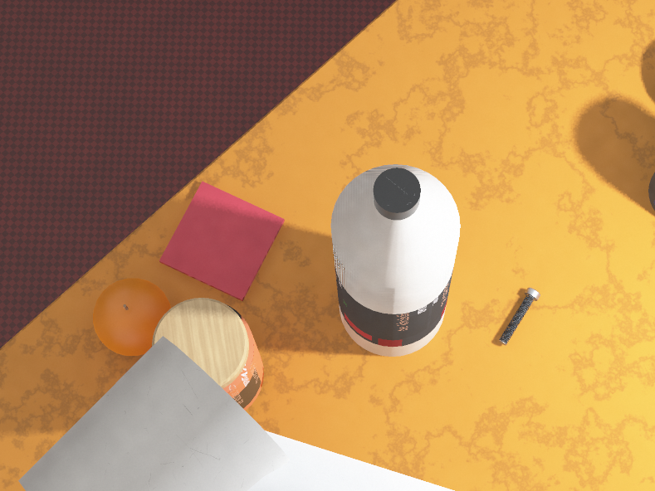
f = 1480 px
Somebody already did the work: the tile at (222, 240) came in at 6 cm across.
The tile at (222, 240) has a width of 6 cm.
